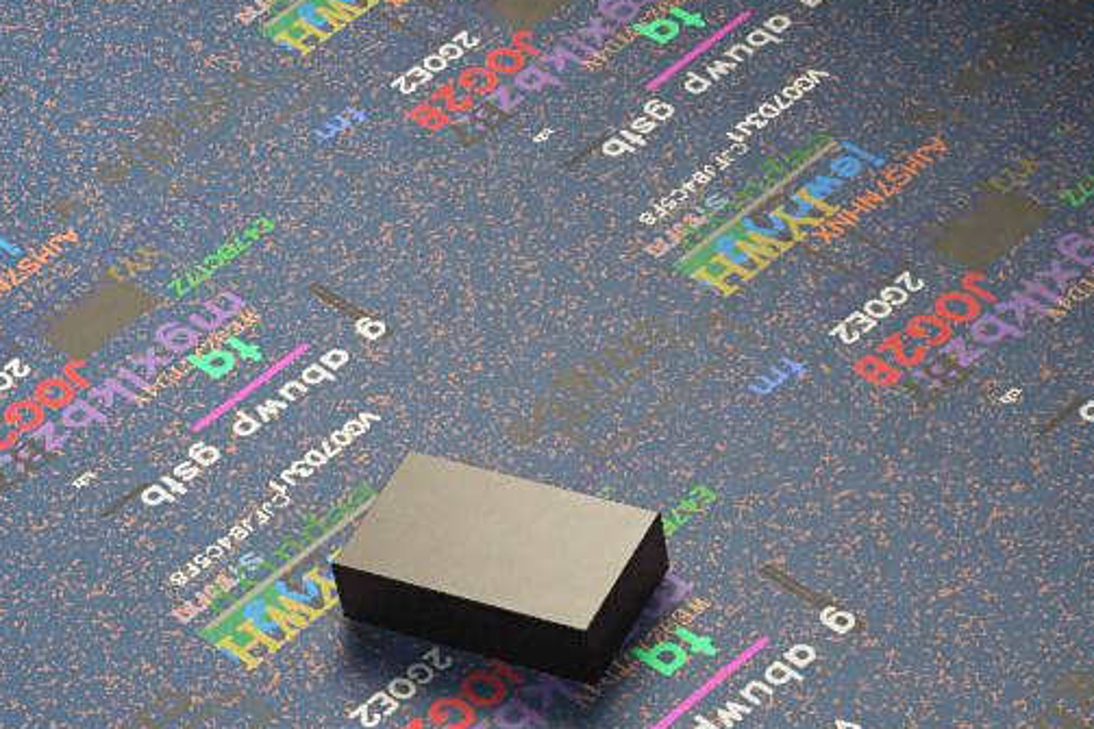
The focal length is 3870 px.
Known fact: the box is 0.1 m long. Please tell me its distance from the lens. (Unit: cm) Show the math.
True size ≈ 10.0 cm (given)
Edges: (357, 526), (645, 604)
Size in pixels = sqrt((645 - 357)^2 + (604 - 526)^2) = 298 px
Distance = focal length * true size / size in pixels = 3870 * 10.0 / 298 = 129.9 cm
